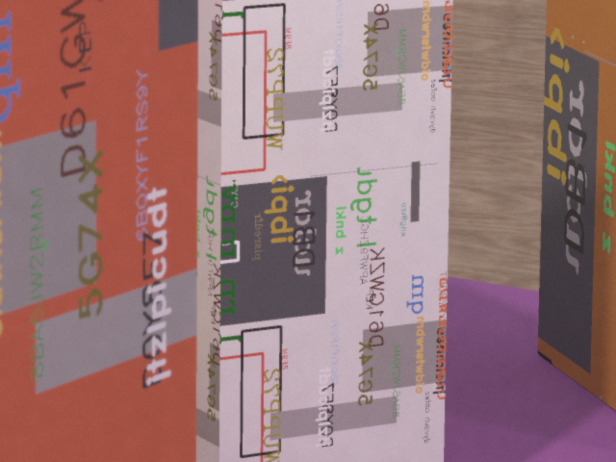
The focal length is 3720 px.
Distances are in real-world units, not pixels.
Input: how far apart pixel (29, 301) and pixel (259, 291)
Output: 31cm
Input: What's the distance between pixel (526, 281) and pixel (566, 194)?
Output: 234cm
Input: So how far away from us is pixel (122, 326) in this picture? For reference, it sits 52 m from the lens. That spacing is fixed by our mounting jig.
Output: I think there's been a mix-up: it looks like 52cm, not 52 m.
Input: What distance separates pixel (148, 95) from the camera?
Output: 52cm
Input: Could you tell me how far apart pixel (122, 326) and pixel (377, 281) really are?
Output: 31cm
